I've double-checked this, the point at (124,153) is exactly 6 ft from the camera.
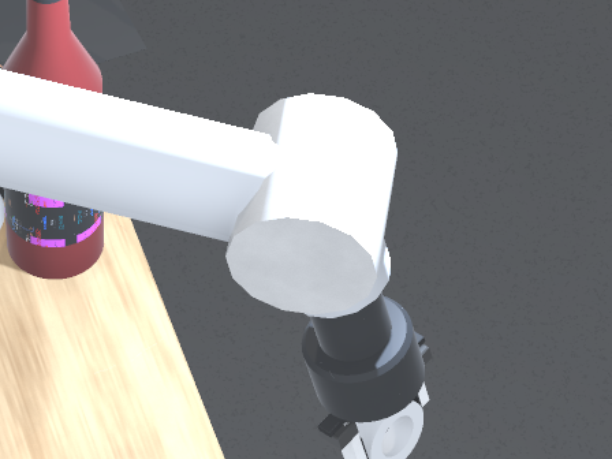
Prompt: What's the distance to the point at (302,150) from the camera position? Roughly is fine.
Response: 6 ft

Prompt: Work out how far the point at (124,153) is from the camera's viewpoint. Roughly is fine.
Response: 6 ft

